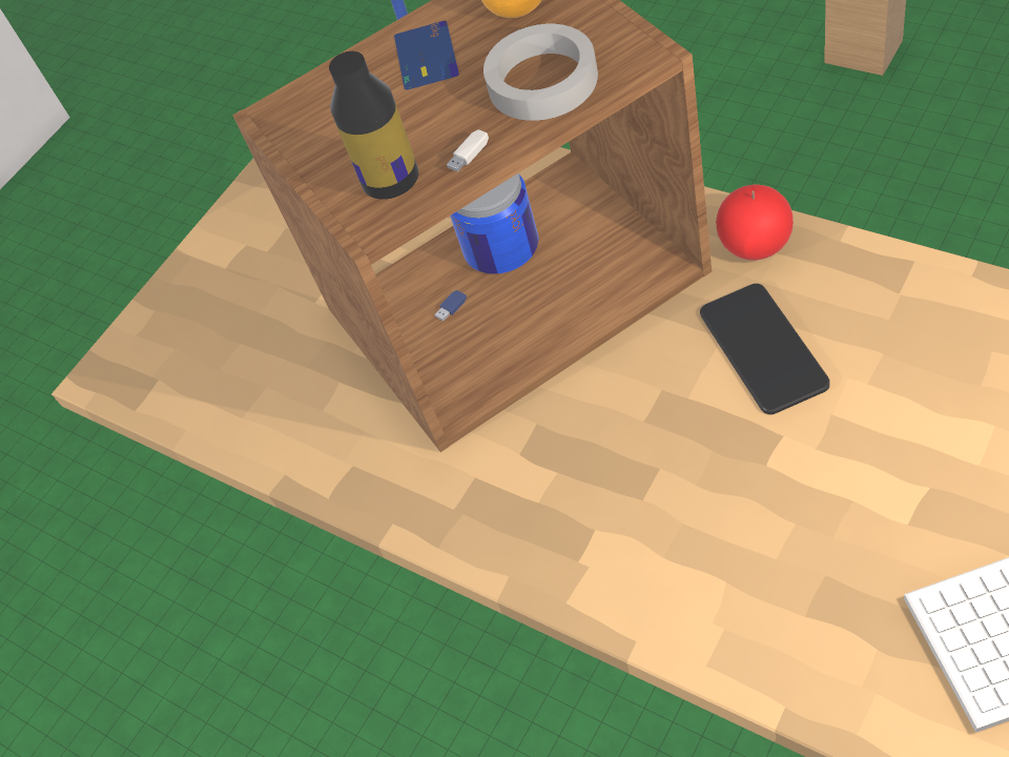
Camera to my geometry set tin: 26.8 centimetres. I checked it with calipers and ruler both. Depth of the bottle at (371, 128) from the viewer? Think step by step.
True size ≈ 13.6 cm
Opposite edges: (341, 53), (398, 194)
Size in the image = sqrt((398 - 341)^2 + (194 - 53)^2) = 152 px
Focal length ≈ 1230 px
Depth = focal length * true size / size in the image = 1230 * 13.6 / 152 = 110.1 cm
